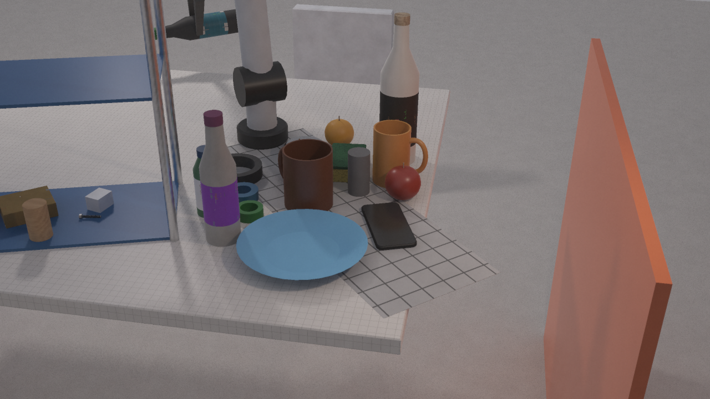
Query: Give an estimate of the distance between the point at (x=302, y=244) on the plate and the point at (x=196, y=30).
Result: Approximately 0.89 meters
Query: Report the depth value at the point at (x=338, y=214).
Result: Approximately 1.38 meters
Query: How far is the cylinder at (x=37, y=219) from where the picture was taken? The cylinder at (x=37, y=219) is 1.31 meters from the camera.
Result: 1.31 meters
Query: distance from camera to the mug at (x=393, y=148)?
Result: Approximately 1.47 meters
